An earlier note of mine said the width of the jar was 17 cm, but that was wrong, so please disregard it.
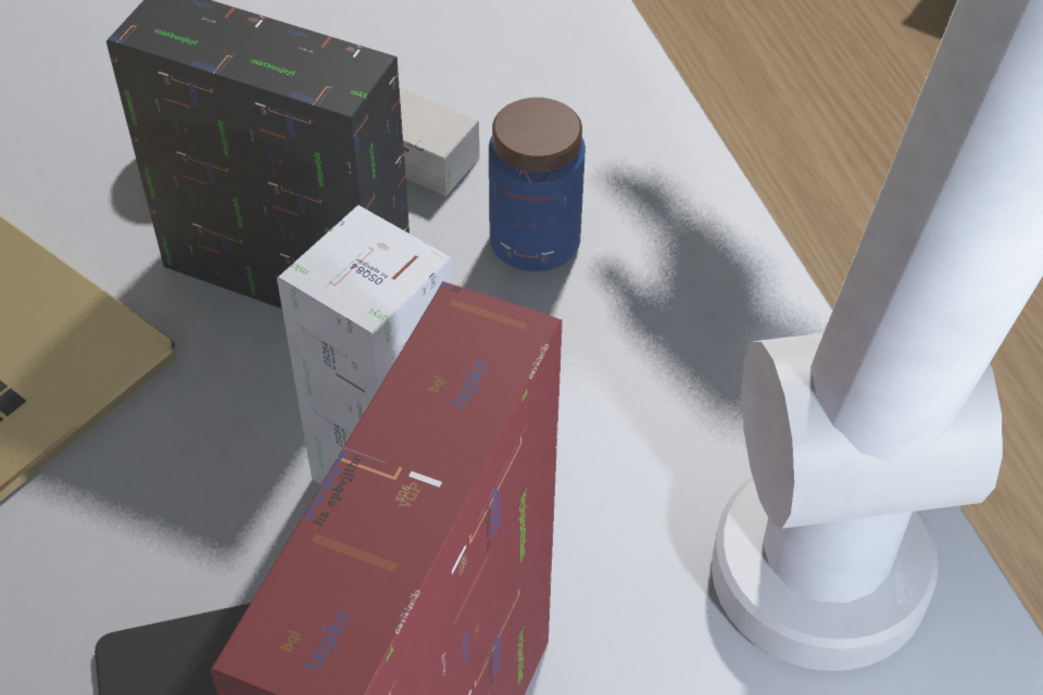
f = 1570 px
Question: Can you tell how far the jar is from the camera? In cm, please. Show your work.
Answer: Actual size ≈ 6.3 cm
Opposite edges: (489, 184), (582, 184)
Size in the image = 582 − 489 = 93 px
Distance = focal length × actual size ÷ size in the image = 1570 × 6.3 ÷ 93 = 106.4 cm
